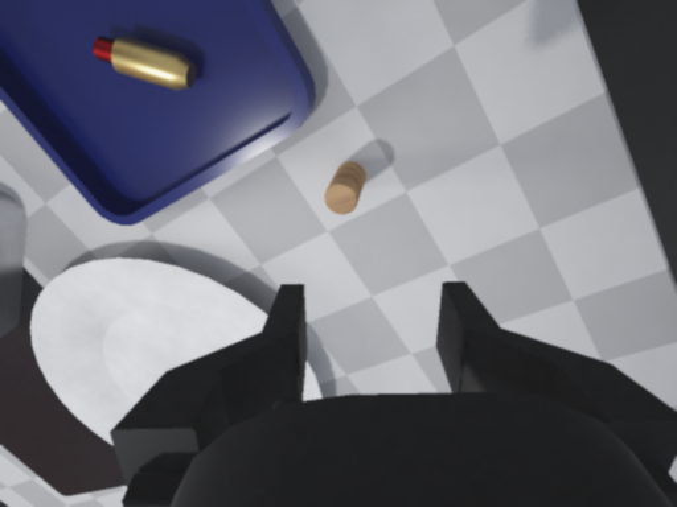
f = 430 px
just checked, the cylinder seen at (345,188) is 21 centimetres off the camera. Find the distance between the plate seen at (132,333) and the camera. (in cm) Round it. 33
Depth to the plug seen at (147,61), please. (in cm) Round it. 21
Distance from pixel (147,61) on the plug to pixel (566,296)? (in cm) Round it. 26
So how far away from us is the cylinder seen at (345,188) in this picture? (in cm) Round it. 21
